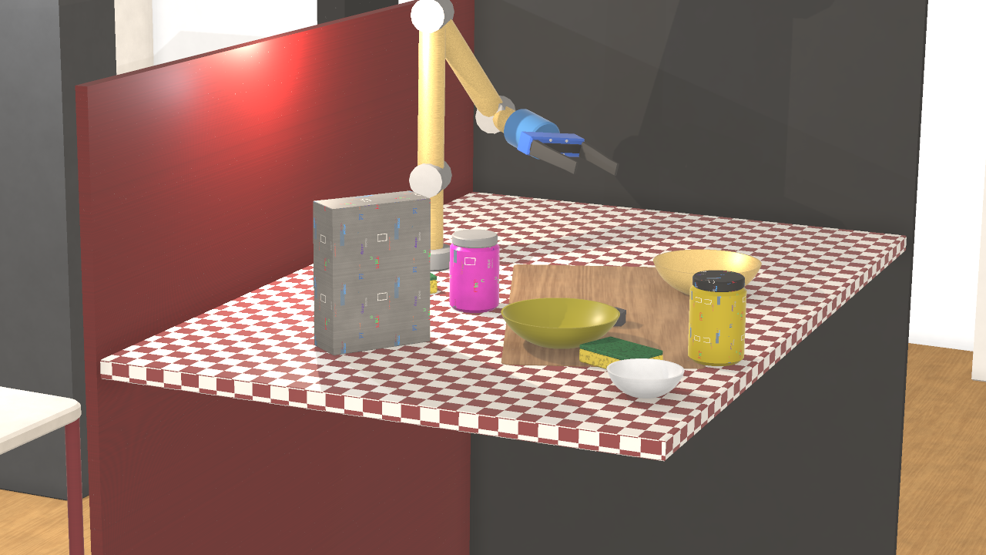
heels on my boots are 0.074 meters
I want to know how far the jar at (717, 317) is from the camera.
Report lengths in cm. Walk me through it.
Real span ≈ 8.0 cm
Endpoints: (688, 316), (745, 319)
Span in pixels = √((745 - 688)² + (319 - 316)²) = 57 px
Focal length ≈ 2250 px
Depth = focal length × real span / span in pixels = 2250 × 8.0 / 57 = 315.8 cm
